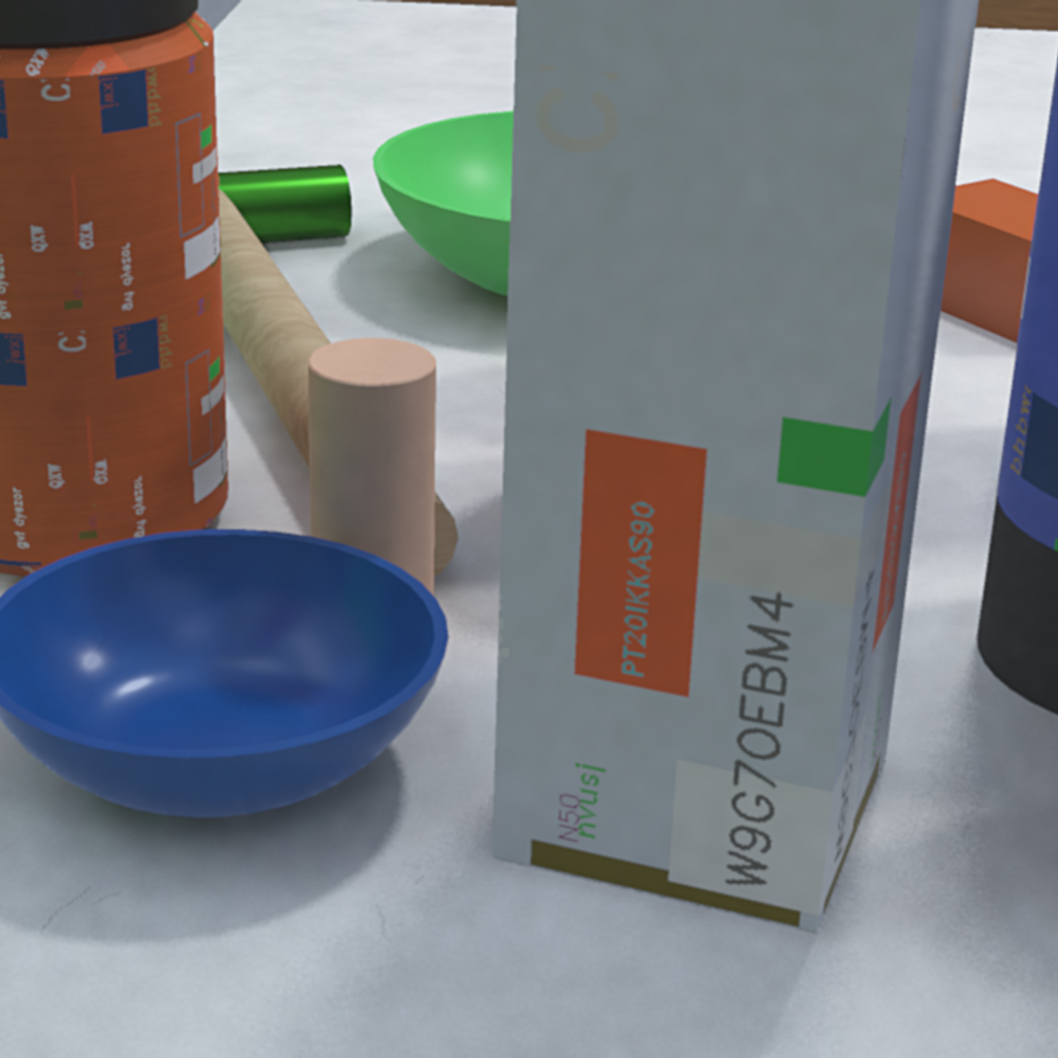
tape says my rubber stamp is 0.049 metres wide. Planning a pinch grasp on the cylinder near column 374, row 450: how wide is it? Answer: approx. 0.029 metres
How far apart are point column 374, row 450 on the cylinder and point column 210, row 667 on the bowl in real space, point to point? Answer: approx. 0.063 metres
